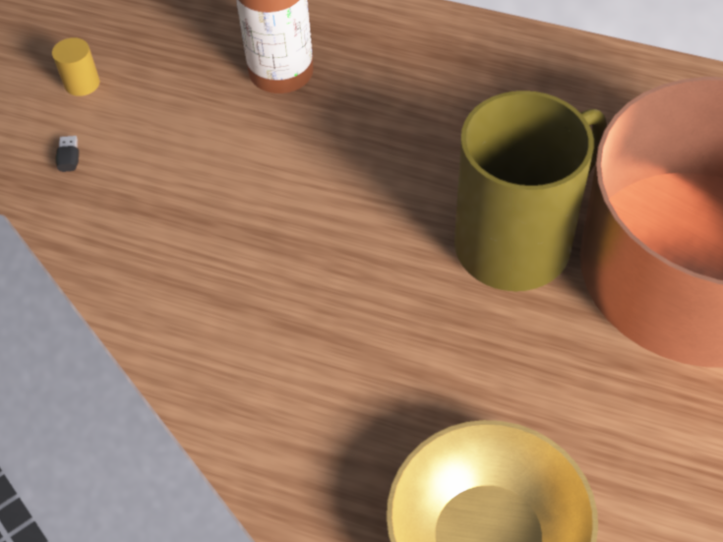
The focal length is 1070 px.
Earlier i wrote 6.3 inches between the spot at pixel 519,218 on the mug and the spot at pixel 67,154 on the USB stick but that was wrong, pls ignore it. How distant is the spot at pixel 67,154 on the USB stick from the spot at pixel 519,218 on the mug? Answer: 13.6 inches
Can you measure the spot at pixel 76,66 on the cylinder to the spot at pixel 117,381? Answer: 10.6 inches
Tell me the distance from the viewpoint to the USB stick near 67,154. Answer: 31.4 inches
